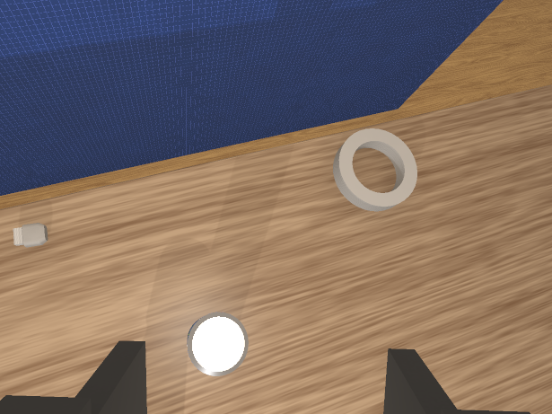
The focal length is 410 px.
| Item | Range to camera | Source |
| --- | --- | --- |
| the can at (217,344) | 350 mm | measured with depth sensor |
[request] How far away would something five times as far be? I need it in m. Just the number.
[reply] 1.75
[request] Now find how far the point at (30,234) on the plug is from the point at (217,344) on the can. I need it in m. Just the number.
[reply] 0.265
